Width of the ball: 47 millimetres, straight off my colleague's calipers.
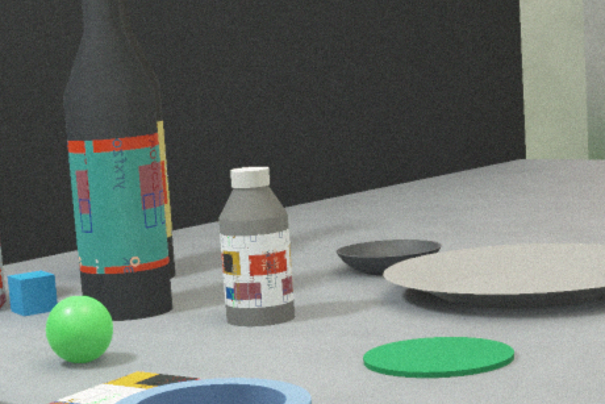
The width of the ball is 47 millimetres.
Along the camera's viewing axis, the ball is 990 millimetres out.
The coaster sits 927 millimetres from the camera.
